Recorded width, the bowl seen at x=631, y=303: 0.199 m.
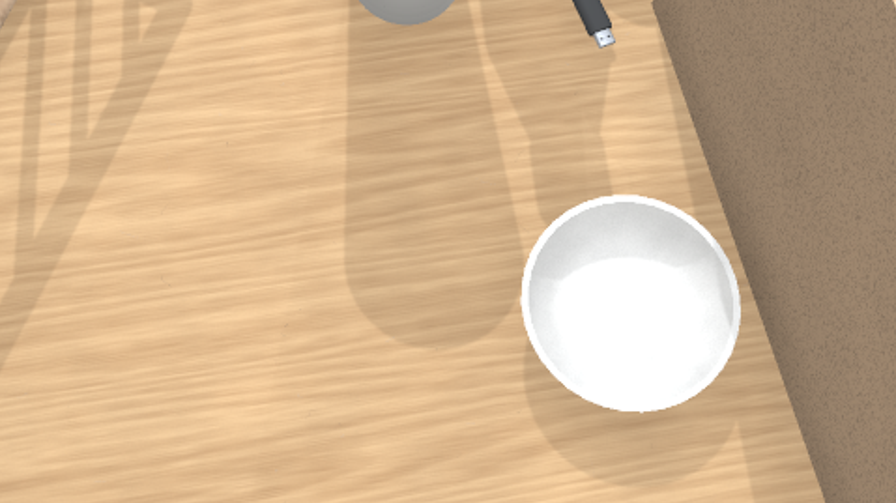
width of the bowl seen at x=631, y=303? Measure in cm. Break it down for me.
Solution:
Actual size = 19.9 cm (given)
Answer: 19.9 cm
